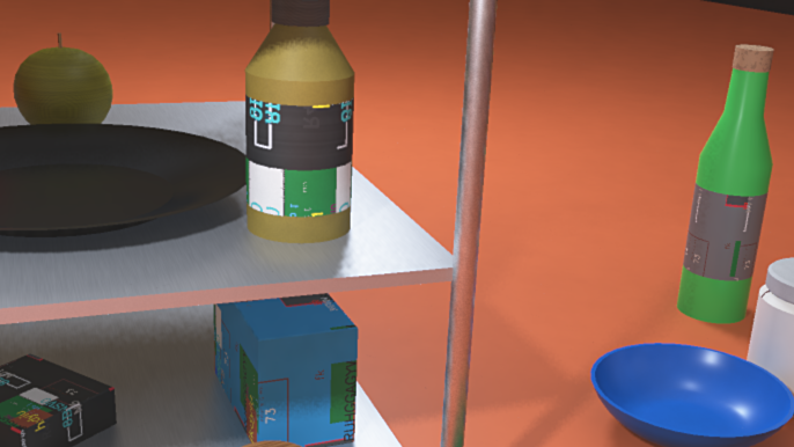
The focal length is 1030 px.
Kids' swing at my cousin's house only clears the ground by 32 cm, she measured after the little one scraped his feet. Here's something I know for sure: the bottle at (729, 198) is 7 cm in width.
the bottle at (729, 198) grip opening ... 7 cm
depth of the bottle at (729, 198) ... 103 cm
